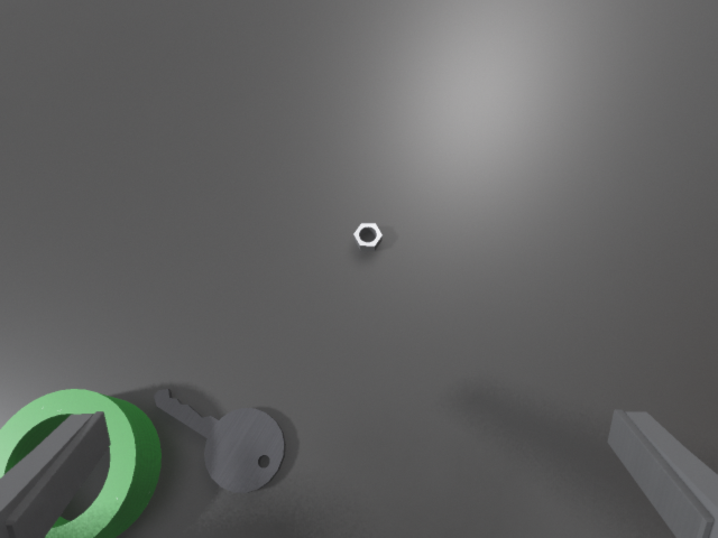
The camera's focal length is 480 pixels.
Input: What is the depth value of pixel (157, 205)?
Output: approximately 202 mm
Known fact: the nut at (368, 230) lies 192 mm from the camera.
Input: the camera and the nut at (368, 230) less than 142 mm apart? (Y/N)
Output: N
